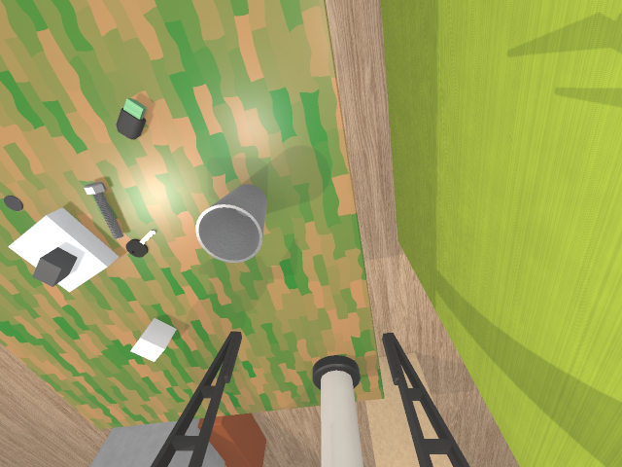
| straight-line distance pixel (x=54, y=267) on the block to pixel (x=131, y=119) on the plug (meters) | 0.22 |
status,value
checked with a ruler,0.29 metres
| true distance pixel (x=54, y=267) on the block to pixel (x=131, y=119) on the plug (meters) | 0.29 |
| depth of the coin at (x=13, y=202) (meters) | 0.47 |
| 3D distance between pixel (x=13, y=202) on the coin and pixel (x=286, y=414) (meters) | 2.39 |
